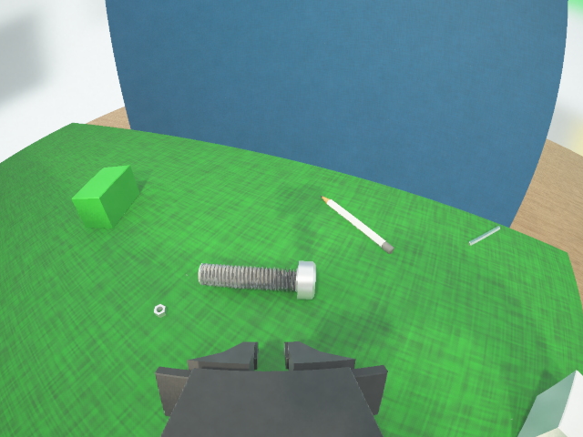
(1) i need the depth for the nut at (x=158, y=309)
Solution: 20.3 cm
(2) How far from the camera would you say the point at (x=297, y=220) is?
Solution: 30.1 cm
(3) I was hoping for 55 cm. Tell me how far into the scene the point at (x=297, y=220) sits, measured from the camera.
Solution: 30.1 cm
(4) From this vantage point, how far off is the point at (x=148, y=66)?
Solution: 83 cm
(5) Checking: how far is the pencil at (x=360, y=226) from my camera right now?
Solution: 28.3 cm
